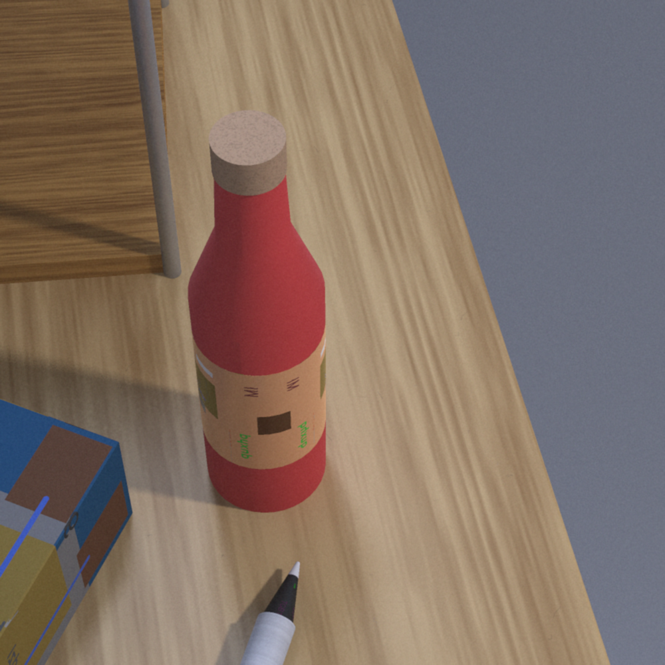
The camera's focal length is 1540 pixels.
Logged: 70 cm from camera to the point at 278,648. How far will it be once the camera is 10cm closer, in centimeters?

60cm

